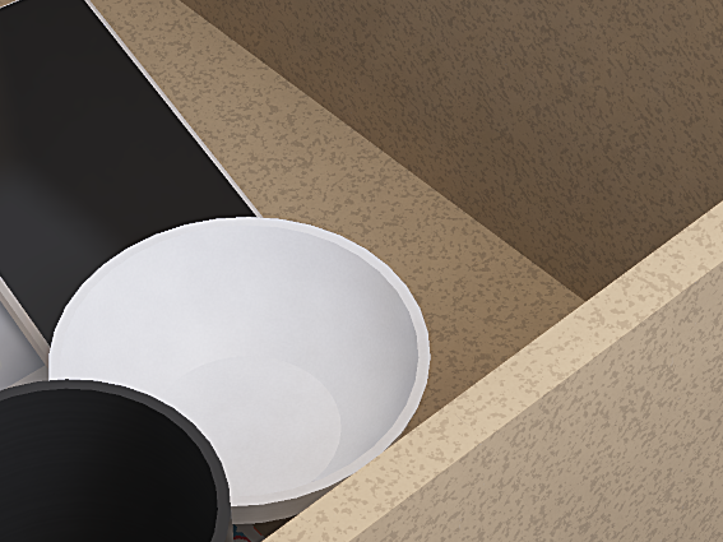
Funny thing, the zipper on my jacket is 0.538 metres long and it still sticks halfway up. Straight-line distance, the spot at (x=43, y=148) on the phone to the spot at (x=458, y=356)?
~0.138 metres.

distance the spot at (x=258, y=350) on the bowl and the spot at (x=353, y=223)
~0.061 metres.

